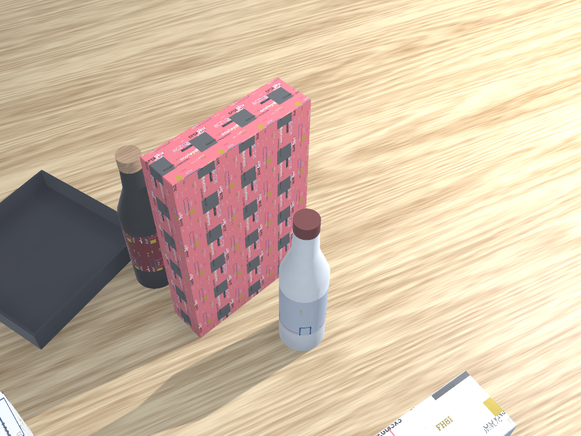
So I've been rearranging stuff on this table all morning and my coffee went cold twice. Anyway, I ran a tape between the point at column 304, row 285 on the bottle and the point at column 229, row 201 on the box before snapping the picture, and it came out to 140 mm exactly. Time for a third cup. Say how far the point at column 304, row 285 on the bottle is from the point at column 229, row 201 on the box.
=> 140 mm.
